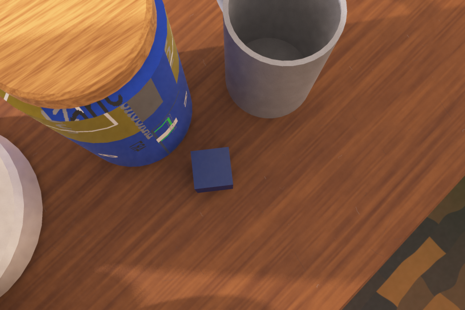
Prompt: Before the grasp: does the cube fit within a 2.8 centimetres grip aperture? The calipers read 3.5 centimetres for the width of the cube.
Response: No.

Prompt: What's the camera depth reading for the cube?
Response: Around 38 centimetres.

